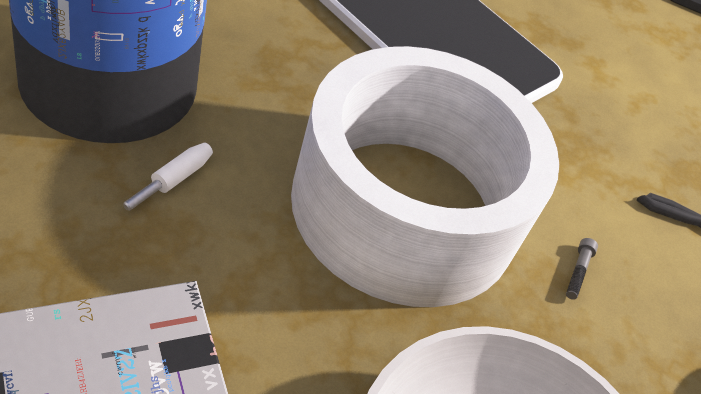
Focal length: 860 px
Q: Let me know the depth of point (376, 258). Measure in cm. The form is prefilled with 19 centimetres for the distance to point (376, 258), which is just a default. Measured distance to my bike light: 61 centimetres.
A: approx. 31.8 cm
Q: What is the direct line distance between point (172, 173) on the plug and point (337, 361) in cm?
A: approx. 10 cm
